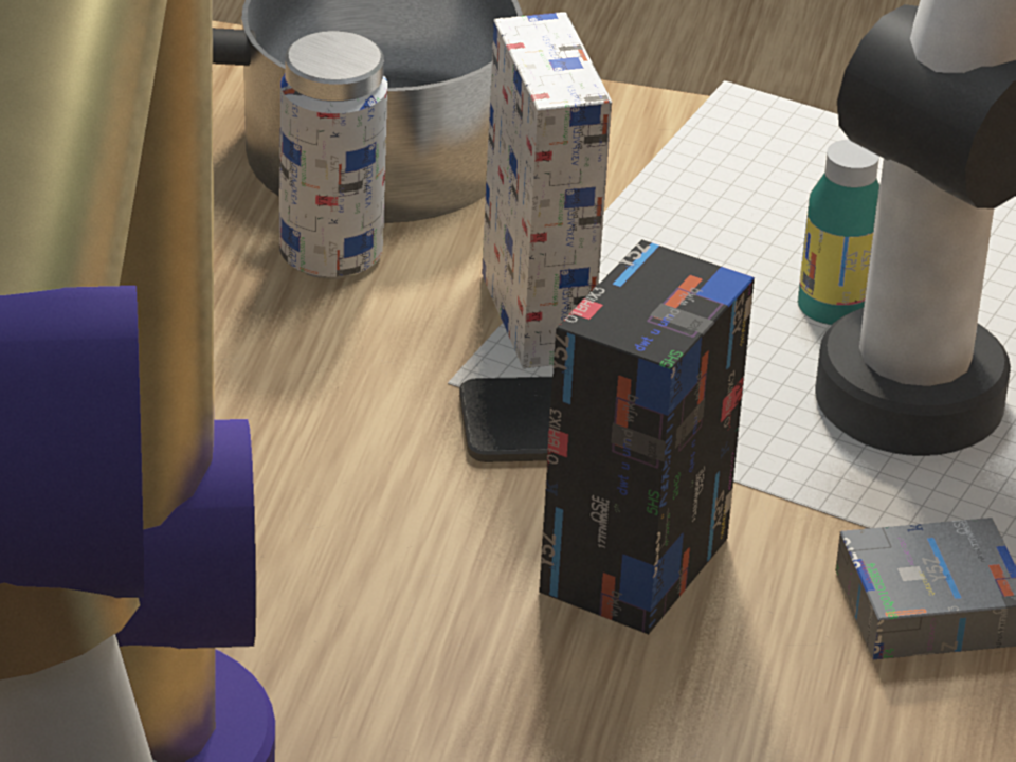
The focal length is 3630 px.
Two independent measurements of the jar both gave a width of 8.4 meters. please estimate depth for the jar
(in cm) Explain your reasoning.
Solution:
8.4 meters can't be right, so I'll go by the picture.
True size ≈ 6.0 cm
Edges: (281, 154), (384, 156)
Apparent size = sqrt((384 - 281)^2 + (156 - 154)^2) = 103 px
Depth = focal length * true size / apparent size = 3630 * 6.0 / 103 = 211.5 cm
